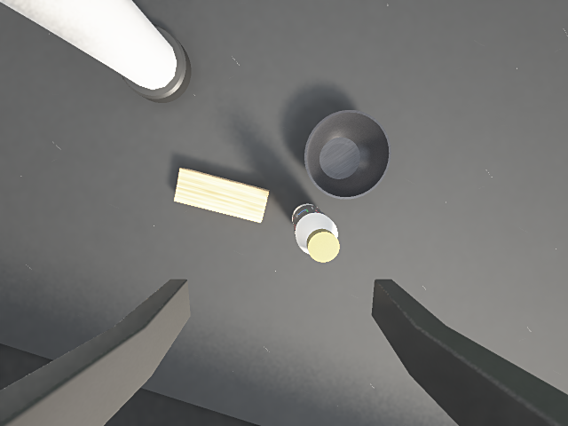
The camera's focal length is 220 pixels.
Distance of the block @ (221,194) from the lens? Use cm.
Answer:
Somewhere near 30.8 centimeters.
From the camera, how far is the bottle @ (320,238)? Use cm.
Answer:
It's 20.4 centimeters away.
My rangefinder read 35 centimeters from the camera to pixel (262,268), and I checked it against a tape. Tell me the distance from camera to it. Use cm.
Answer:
Using the given value, 35 centimeters.
